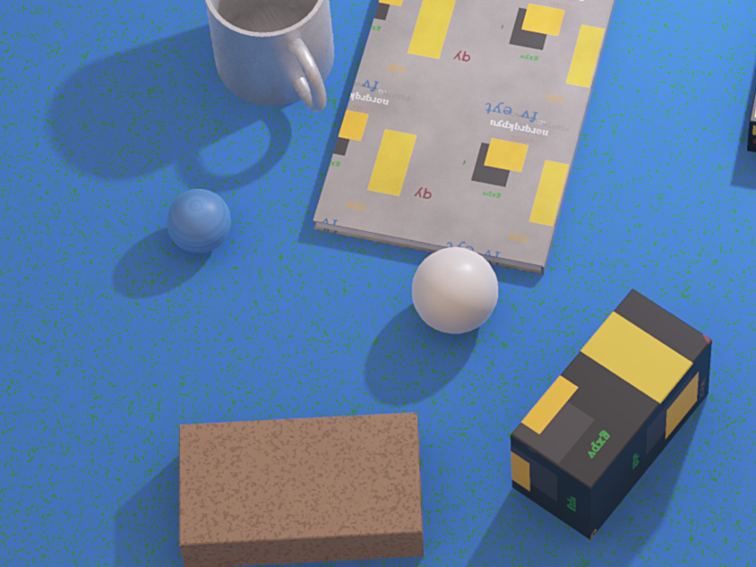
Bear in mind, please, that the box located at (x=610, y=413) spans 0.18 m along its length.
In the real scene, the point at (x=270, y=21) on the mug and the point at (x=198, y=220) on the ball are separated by 0.23 m, point to point.
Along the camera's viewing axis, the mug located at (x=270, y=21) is 2.97 m out.
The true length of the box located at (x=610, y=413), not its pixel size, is 0.18 m.
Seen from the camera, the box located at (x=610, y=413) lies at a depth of 2.69 m.
